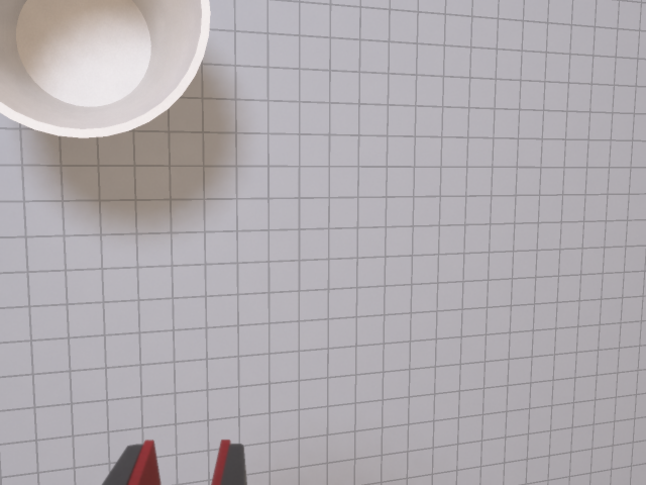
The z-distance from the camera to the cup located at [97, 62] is 29.3 cm.
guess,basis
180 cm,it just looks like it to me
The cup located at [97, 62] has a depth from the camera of 29.3 cm.
